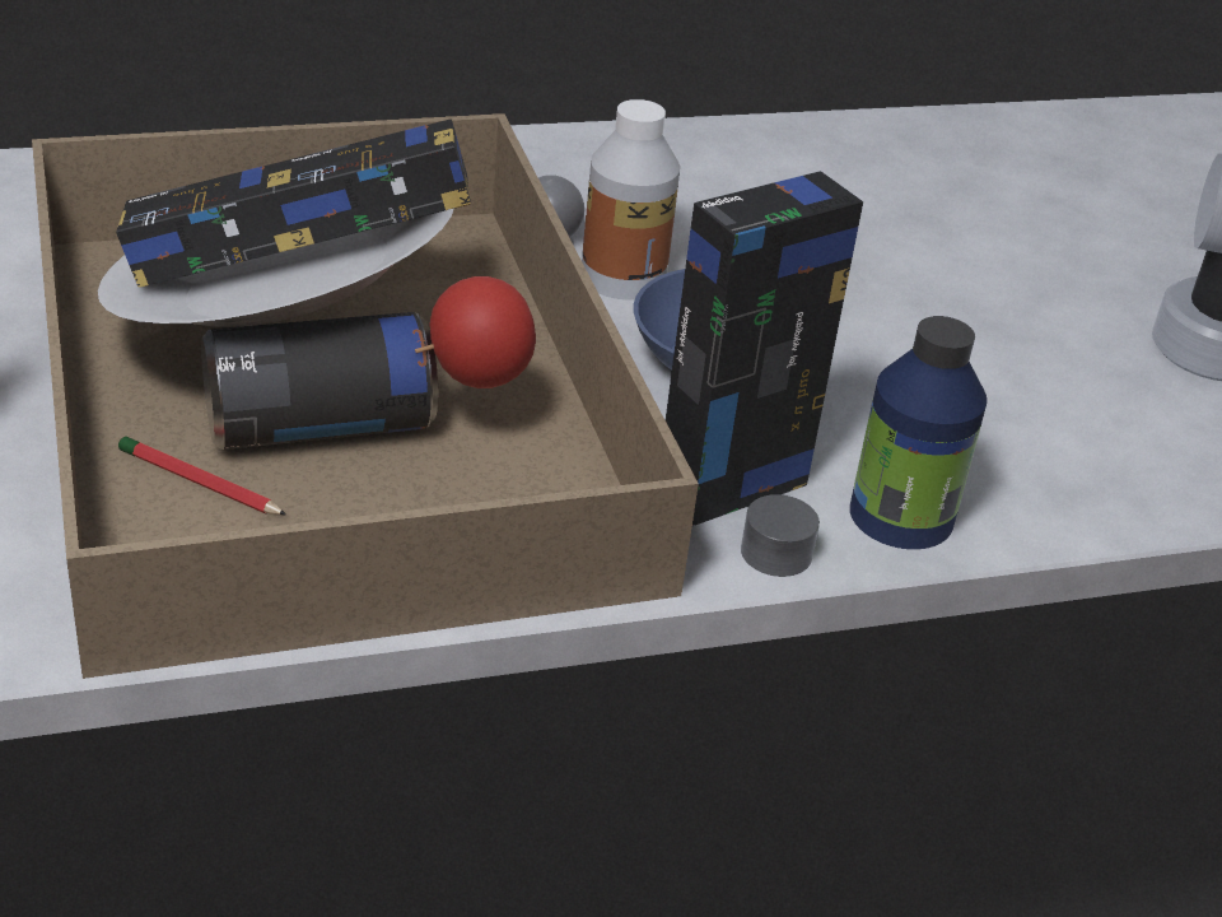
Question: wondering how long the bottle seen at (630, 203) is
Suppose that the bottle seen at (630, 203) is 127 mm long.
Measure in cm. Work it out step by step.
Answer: True size ~ 12.7 cm (from the question)
No estimate is needed, so the answer is 12.7 cm.
